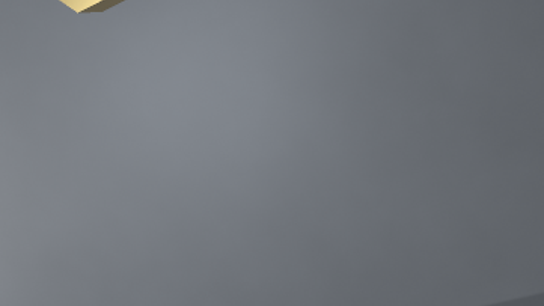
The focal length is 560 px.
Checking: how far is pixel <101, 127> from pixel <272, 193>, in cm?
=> Measured point to point, pixel <101, 127> and pixel <272, 193> are 7.5cm apart.
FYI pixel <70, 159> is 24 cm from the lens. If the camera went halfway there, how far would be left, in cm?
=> That comes to 12cm.
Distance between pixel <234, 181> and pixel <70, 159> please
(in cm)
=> Between pixel <234, 181> and pixel <70, 159>, the distance is 6.9cm.
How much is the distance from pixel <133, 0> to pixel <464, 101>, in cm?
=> The straight-line distance between pixel <133, 0> and pixel <464, 101> is 13.4cm.
